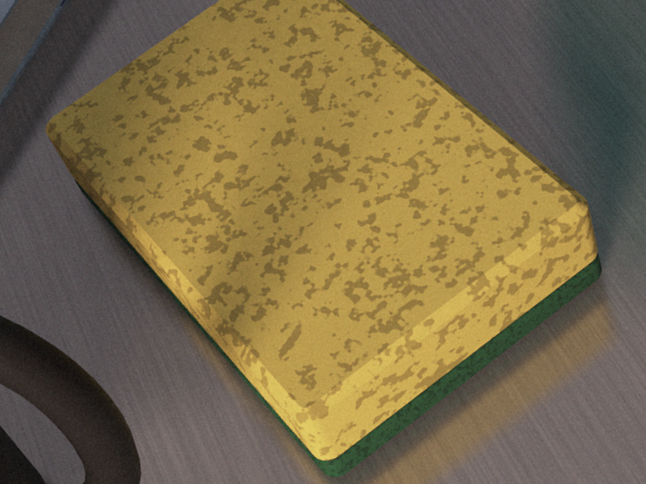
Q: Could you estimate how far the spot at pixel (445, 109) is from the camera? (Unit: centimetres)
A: 34.1 centimetres.
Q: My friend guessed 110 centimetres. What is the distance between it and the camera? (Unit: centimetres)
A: 34.1 centimetres.
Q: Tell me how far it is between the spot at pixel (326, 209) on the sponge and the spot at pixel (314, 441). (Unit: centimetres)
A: 5 centimetres.
